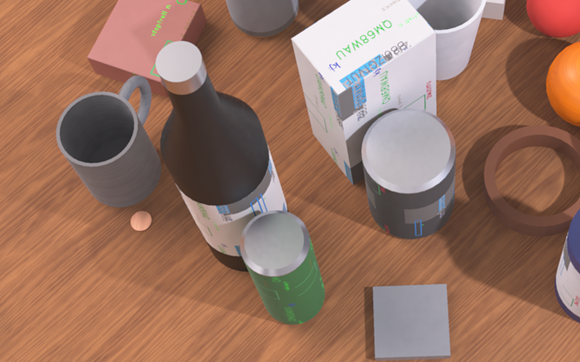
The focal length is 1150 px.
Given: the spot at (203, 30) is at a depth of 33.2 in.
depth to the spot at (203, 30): 33.2 in
